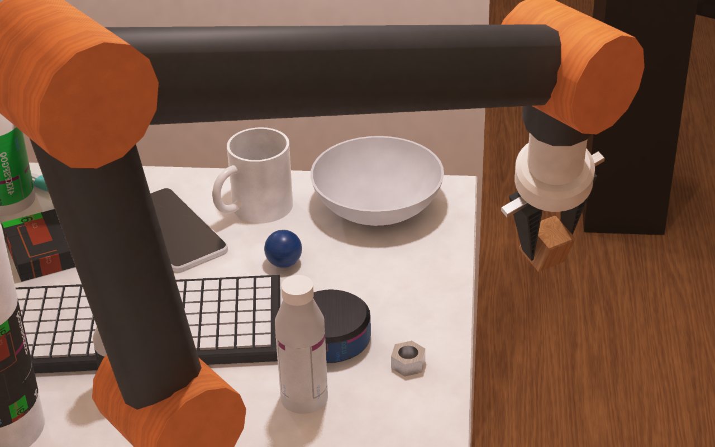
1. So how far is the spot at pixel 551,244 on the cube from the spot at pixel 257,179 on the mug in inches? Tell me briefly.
Approximately 15 inches.
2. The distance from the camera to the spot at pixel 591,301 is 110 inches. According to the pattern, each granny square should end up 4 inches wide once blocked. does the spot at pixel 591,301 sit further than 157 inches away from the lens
no
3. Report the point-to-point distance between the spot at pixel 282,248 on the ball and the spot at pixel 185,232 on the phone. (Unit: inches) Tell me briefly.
6 inches
